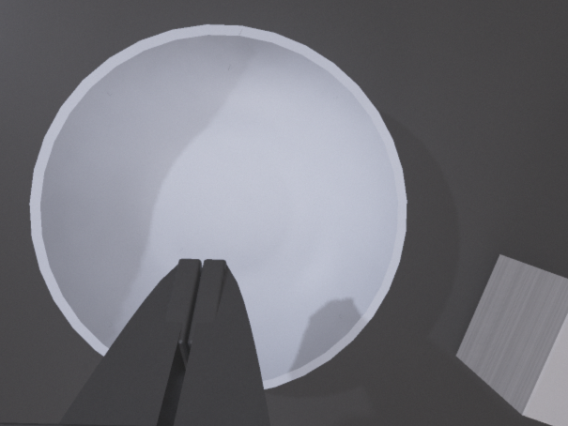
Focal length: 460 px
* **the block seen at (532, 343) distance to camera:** 0.15 m.
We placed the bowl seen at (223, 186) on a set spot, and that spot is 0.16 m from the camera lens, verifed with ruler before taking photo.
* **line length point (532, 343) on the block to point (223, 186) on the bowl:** 0.11 m.
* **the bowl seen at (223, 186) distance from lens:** 0.16 m.
